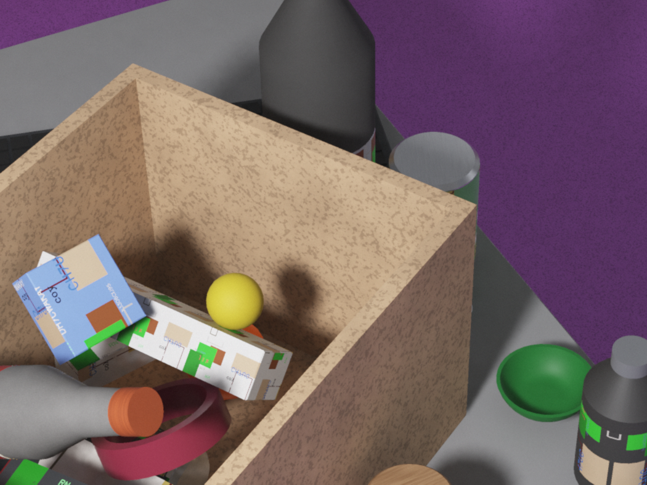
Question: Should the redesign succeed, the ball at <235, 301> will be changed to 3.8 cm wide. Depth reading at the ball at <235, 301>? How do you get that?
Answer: Physical size ≈ 3.9 cm
Opposite edges: (206, 301), (263, 301)
Size in pixels = 263 - 206 = 57 px
Focal length ≈ 1800 px
Distance = focal length × physical size / size in pixels = 1800 × 3.9 / 57 = 123.2 cm
